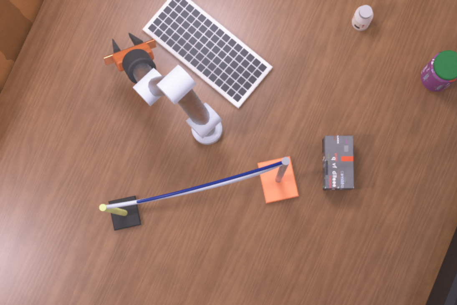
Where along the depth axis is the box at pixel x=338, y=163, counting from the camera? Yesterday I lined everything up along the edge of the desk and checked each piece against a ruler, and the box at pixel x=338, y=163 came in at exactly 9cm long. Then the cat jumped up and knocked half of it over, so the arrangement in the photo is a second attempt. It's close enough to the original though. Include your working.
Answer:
Actual span = 9.0 cm (your figure)
Endpoints: (337, 135), (338, 190)
Span in the image = √((338 − 337)² + (190 − 135)²) = 55 px
Focal length ≈ 810 px
Distance = focal length × actual span / span in the image = 810 × 9.0 / 55 = 132.5 cm
